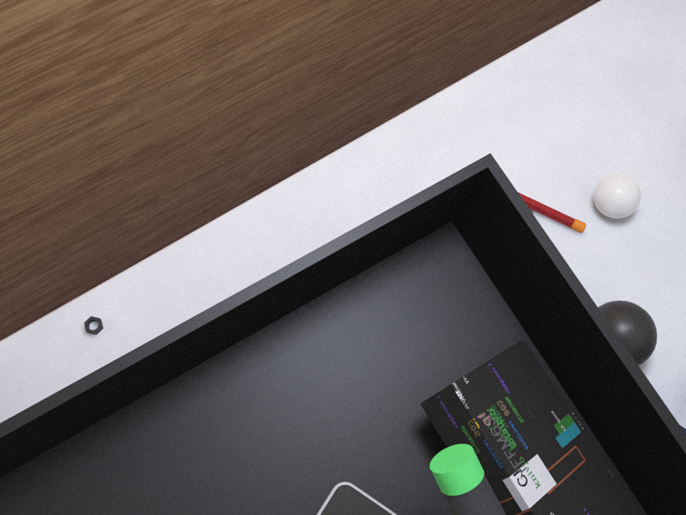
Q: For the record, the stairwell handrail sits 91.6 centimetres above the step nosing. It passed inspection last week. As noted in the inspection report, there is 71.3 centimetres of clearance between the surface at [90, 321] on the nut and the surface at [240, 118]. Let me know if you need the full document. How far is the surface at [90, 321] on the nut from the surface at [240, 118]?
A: 71.3 centimetres
